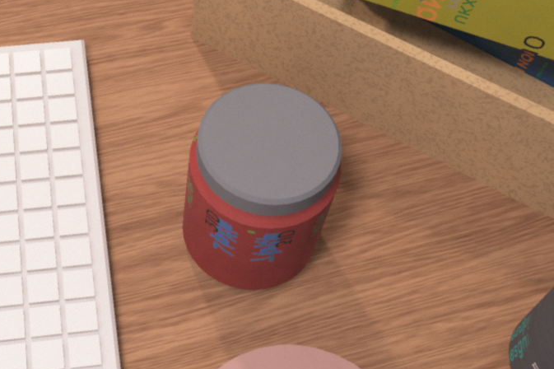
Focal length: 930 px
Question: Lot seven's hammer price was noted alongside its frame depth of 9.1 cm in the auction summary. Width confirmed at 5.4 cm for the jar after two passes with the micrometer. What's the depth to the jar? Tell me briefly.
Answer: The camera is 32.4 cm from the jar.

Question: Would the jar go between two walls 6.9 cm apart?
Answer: yes

